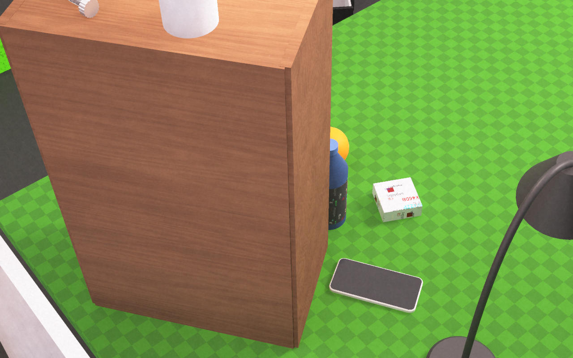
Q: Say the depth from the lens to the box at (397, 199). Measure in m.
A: approximately 1.548 m
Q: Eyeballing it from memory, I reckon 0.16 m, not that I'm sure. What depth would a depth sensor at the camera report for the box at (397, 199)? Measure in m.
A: approximately 1.548 m
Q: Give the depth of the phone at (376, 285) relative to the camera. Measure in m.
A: approximately 1.443 m
